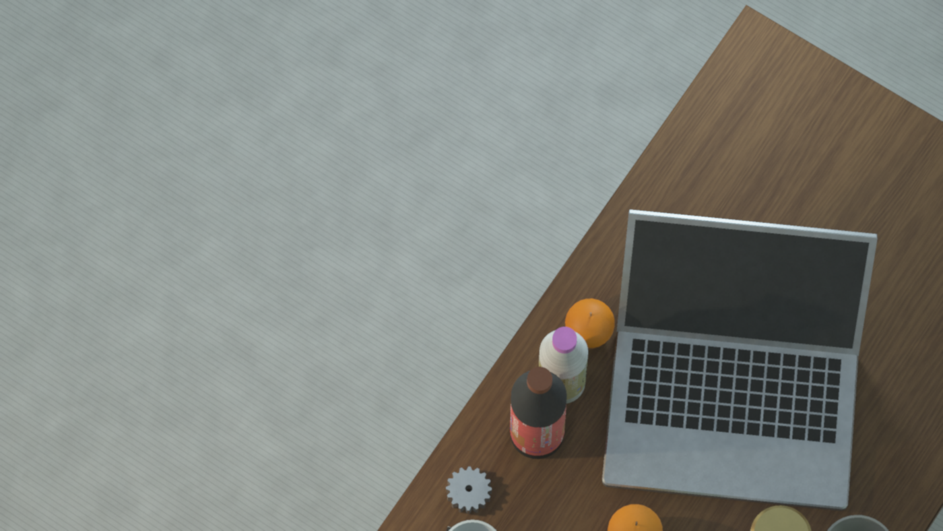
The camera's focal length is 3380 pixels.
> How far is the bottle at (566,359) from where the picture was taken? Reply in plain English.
Roughly 411 centimetres.
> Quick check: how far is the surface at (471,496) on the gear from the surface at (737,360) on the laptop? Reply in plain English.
About 38 centimetres, straight-line.
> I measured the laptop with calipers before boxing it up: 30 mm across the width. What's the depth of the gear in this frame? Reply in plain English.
Depth: 418 centimetres.
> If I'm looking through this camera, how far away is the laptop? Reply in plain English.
Looks like 424 centimetres.
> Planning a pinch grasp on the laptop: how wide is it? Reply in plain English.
I think there's been a mix-up: it looks like 30 centimetres, not 30 mm.
